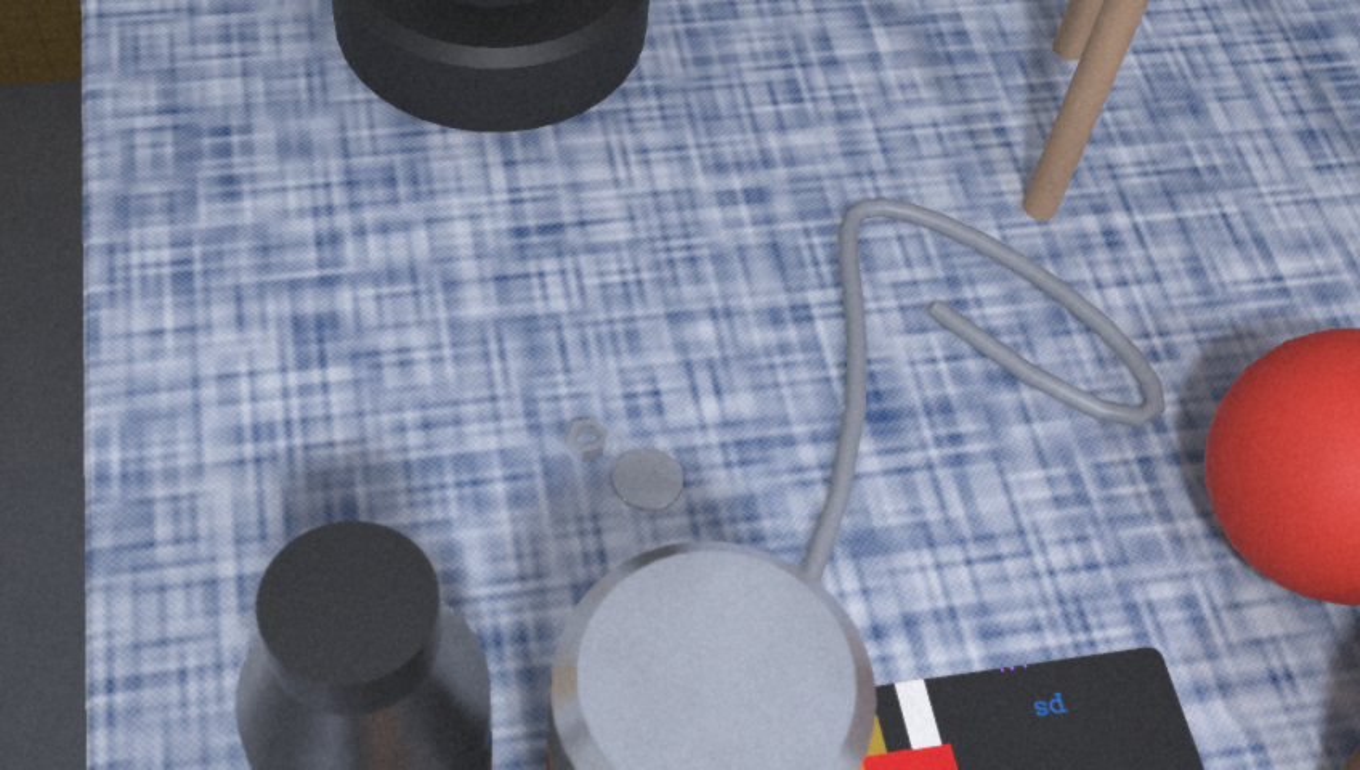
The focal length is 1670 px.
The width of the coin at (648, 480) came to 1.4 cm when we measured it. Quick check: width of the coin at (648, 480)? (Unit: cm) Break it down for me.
True size = 1.4 cm (from the question)
Answer: 1.4 cm
